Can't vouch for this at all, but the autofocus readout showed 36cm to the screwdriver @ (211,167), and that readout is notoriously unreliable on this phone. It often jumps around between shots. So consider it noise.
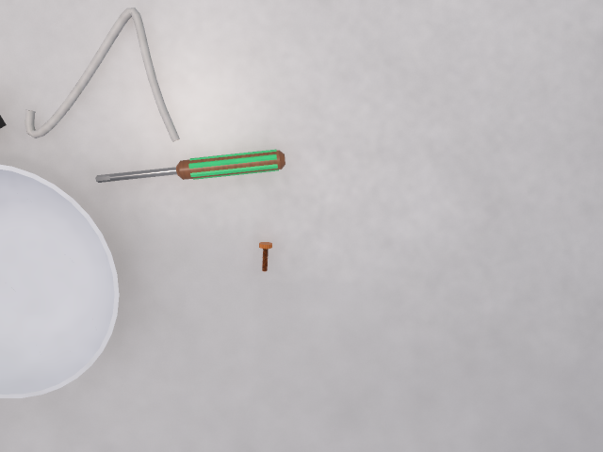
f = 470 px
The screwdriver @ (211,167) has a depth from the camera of 32cm.
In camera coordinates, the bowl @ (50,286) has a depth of 34cm.
